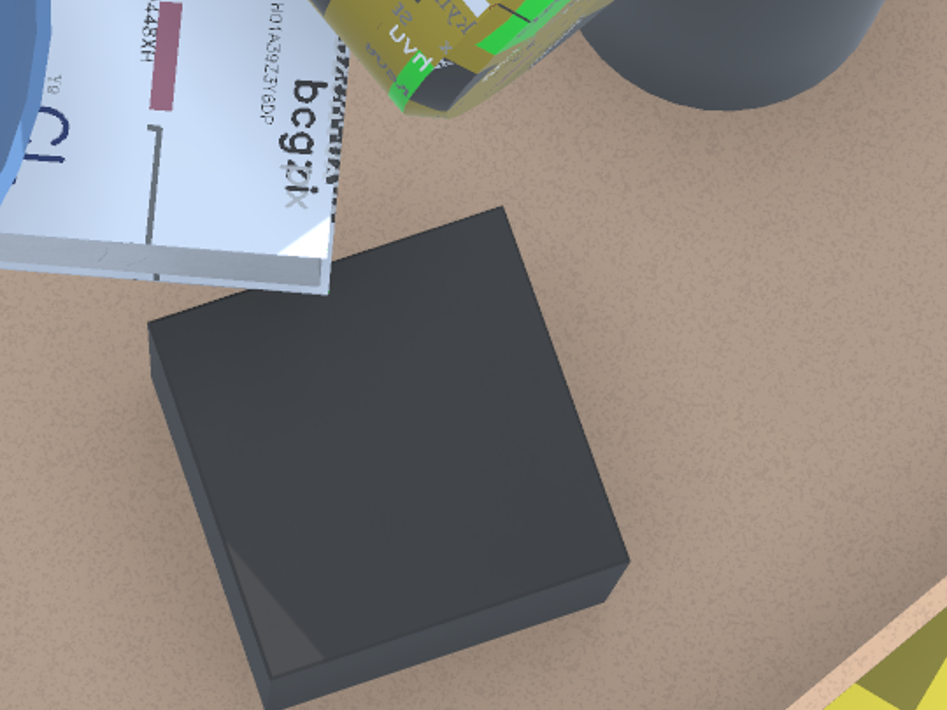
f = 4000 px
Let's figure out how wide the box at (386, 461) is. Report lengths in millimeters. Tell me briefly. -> Around 84 mm across.
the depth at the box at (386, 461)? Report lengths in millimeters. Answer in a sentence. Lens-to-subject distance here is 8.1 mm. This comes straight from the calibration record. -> I think there's been a mix-up: it looks like 858 mm, not 8.1 mm.
